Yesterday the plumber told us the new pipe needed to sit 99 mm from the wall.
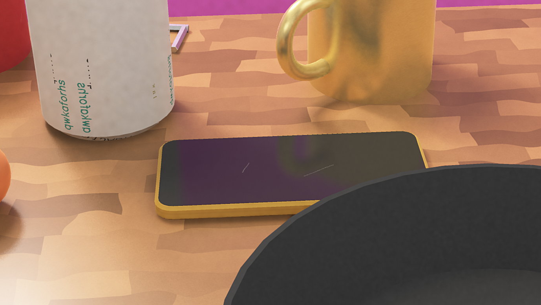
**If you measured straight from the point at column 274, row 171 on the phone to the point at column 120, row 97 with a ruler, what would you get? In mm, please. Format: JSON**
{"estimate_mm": 100}

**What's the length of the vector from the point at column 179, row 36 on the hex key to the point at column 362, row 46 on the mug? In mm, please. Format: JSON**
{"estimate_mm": 152}

